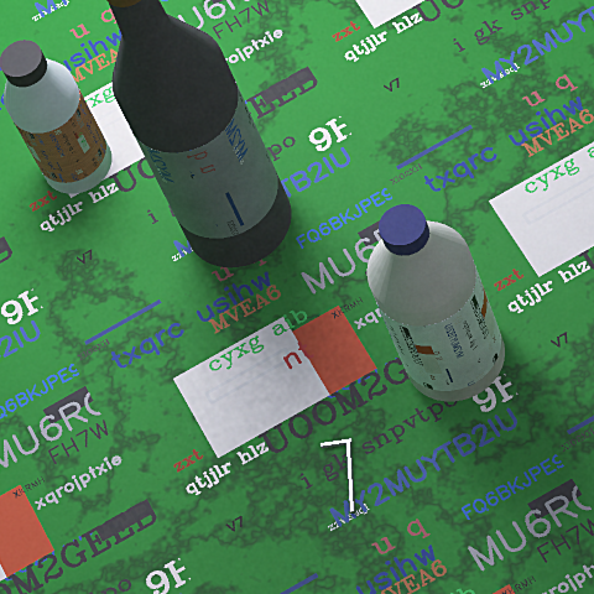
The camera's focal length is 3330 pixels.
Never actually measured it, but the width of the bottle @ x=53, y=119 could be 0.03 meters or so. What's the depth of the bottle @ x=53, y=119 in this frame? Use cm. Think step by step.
True span ≈ 4.9 cm
Edges: (20, 132), (83, 98)
Span in pixels = √((83 − 20)² + (132 − 98)²) = 72 px
Depth = focal length × true span / span in pixels = 3330 × 4.9 / 72 = 226.6 cm
